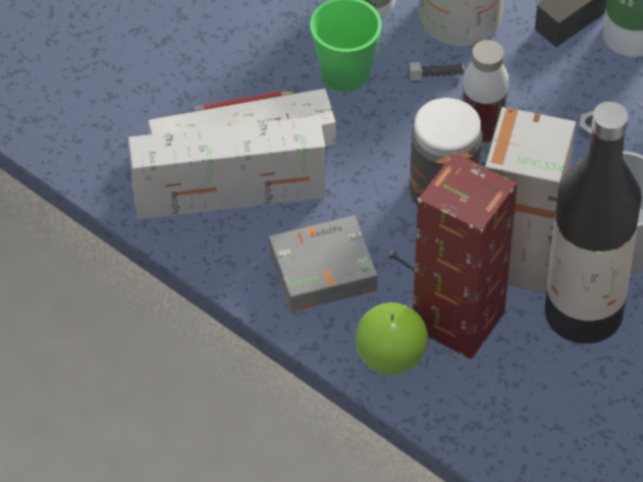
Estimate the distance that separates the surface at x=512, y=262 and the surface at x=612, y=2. Approximately 0.32 m.
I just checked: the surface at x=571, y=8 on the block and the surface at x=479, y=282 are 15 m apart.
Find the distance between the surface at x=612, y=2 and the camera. 2.76 m, roughly.
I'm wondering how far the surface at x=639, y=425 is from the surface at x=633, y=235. The distance is about 0.19 m.
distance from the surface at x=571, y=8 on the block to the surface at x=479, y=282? Roughly 0.42 m. The 15 m figure must have the wrong number or unit.
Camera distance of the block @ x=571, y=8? Looks like 2.79 m.
